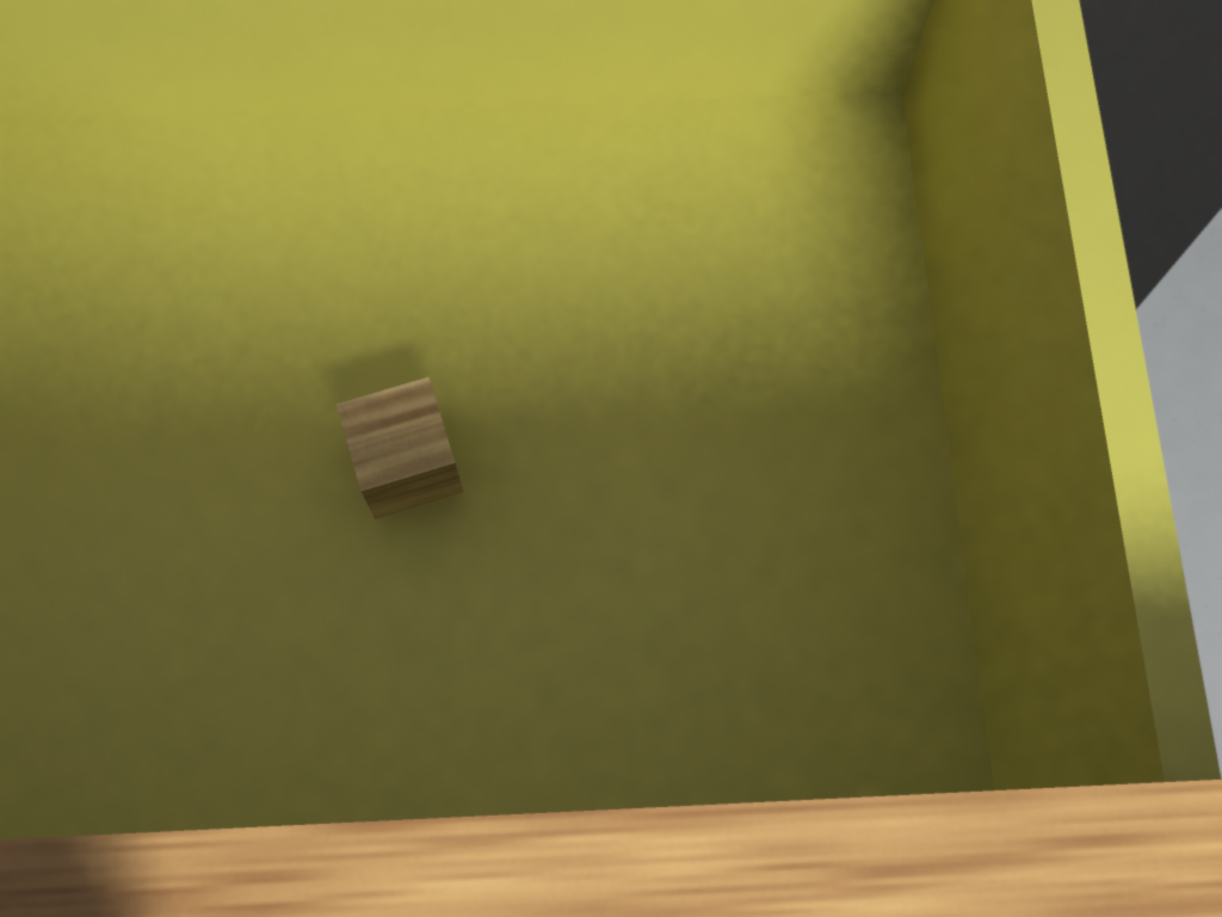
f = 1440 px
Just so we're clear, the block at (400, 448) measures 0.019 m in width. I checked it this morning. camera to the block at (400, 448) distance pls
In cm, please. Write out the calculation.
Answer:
Real span ≈ 1.9 cm (from the question)
Endpoints: (353, 462), (445, 435)
Span in the image = √((445 − 353)² + (462 − 435)²) = 96 px
Depth = focal length × real span ÷ span in the image = 1440 × 1.9 ÷ 96 = 28.5 cm
